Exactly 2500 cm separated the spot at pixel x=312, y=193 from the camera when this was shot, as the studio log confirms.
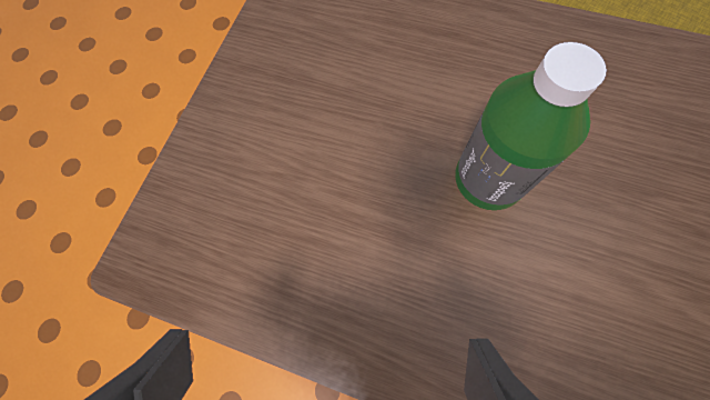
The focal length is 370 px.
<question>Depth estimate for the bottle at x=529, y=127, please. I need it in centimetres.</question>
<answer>20.8 cm</answer>
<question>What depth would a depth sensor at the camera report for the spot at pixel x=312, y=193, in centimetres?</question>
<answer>Roughly 32.4 cm. The 2500 cm figure must have the wrong number or unit.</answer>
